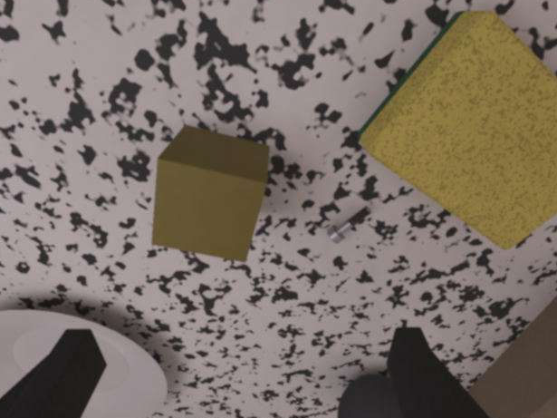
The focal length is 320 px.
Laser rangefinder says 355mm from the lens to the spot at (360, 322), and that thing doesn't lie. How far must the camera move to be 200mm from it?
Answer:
155mm
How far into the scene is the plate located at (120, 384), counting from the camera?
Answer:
about 408mm
